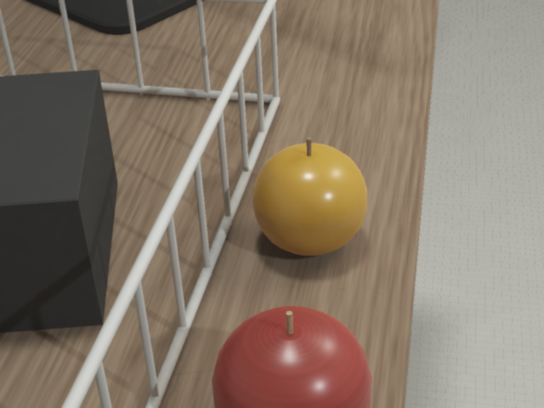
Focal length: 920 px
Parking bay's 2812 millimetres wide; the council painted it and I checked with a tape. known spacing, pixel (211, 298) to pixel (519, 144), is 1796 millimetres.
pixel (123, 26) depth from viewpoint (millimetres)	889
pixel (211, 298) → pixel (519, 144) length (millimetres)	1796
